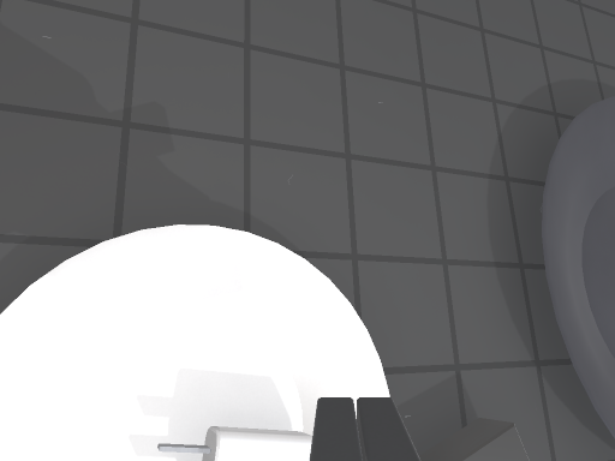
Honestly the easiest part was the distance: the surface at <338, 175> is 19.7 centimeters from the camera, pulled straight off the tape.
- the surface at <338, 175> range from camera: 19.7 centimeters
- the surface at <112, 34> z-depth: 17.6 centimeters
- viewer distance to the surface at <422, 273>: 20 centimeters
